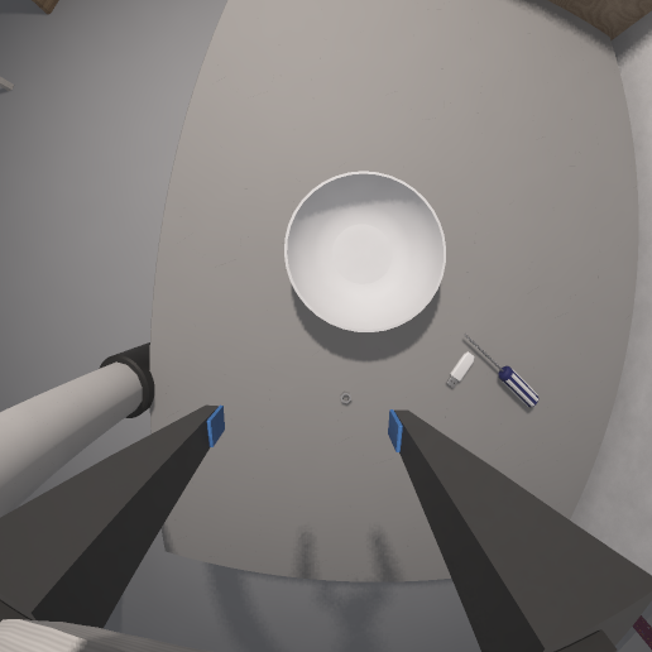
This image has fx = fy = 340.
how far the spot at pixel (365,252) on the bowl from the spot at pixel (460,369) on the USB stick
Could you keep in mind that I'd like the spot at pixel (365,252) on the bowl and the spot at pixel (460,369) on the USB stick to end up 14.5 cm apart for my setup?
19.1 cm
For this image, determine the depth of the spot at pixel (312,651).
130.4 cm
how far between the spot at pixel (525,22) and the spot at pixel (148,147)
120.2 cm
